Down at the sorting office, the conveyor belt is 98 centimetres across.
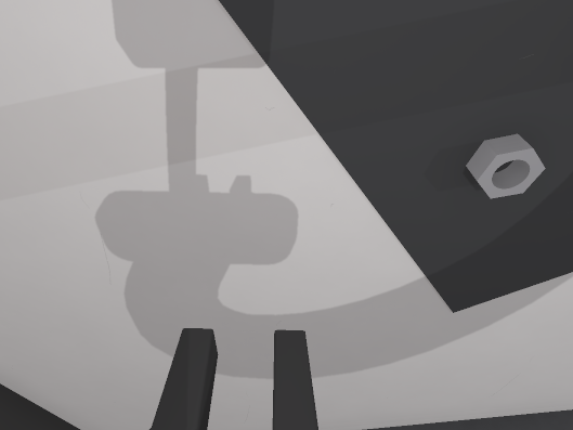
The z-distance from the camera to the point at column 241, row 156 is 27 centimetres.
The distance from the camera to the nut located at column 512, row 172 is 27 centimetres.
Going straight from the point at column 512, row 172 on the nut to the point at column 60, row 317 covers 48 centimetres.
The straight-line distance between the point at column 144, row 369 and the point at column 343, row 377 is 27 centimetres.
